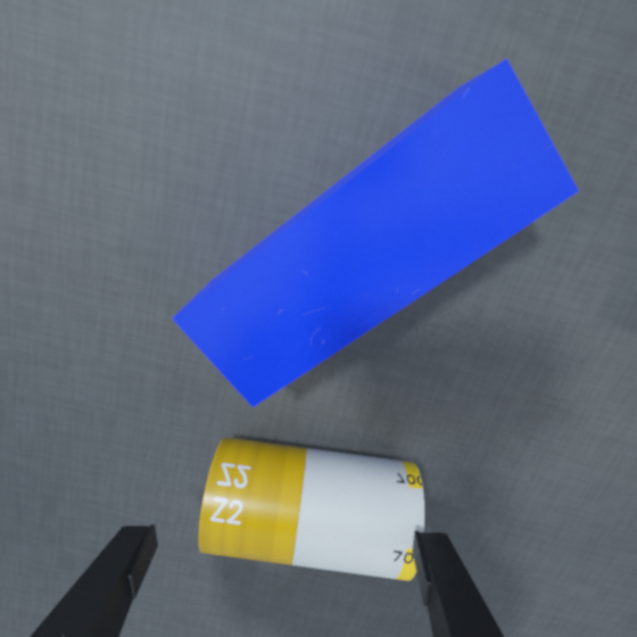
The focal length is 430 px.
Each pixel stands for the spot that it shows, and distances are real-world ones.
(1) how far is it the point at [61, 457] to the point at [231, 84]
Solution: 13.5 centimeters.
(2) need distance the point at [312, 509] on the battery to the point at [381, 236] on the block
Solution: 7.6 centimeters.
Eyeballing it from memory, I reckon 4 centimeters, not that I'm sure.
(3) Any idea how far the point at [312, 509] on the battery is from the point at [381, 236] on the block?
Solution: 7.6 centimeters.
